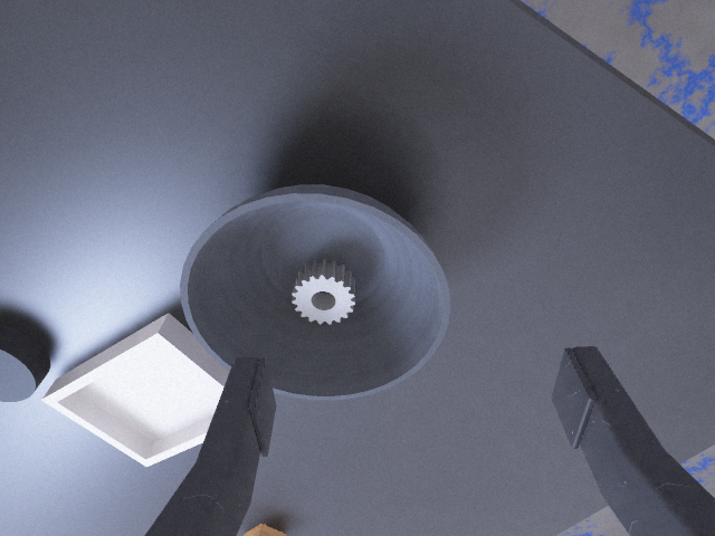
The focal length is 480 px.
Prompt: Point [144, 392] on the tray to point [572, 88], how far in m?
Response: 0.277 m.

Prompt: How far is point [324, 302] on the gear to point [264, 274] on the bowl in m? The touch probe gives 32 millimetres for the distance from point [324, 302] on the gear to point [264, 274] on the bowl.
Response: 0.032 m.

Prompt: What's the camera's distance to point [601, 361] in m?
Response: 0.113 m.

